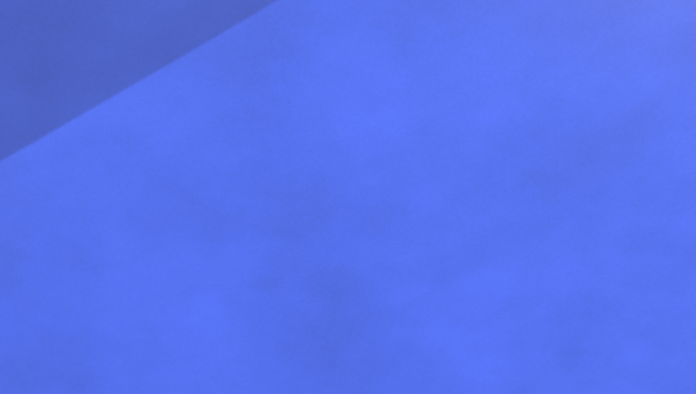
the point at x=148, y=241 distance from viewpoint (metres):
0.394
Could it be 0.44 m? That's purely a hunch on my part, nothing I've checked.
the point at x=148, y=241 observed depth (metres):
0.394
